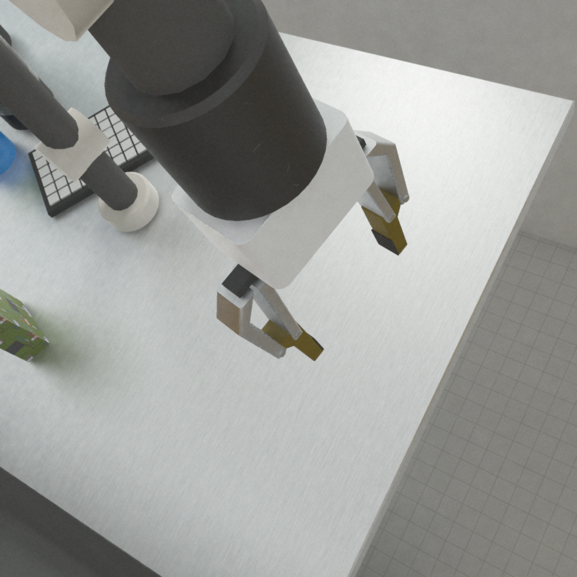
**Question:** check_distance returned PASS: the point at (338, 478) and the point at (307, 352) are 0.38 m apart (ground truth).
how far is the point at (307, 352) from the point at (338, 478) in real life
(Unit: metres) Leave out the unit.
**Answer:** 0.38

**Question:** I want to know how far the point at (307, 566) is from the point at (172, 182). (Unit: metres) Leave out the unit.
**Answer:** 0.546

